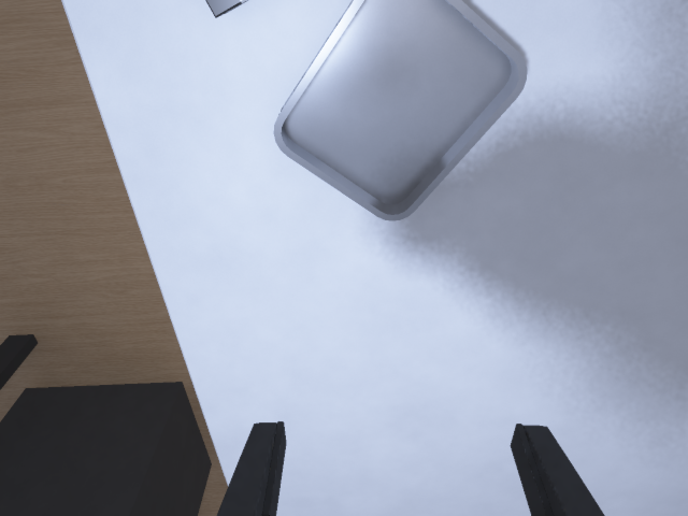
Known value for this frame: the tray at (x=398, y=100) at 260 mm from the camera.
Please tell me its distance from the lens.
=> It's 260 mm.
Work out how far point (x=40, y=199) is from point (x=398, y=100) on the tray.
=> I get 1364 mm.
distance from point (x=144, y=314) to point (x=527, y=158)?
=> I get 1470 mm.
